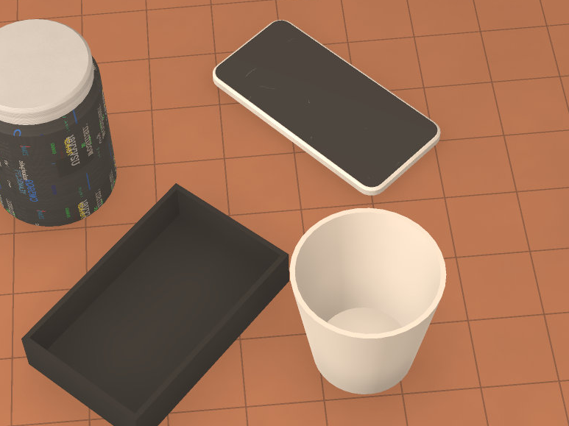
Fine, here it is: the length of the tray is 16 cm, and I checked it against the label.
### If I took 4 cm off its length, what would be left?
12 cm.

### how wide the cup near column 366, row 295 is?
~9.1 cm.

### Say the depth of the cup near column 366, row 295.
~100.4 cm.

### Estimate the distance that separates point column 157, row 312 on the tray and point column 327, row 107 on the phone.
~20.8 cm.

